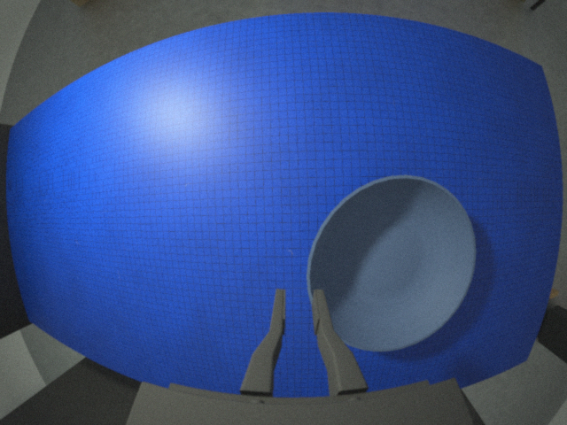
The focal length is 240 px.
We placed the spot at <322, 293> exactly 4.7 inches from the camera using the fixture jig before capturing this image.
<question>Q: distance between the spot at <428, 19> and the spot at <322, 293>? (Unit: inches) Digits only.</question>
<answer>66.6</answer>
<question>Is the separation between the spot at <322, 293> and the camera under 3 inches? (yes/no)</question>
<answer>No.</answer>
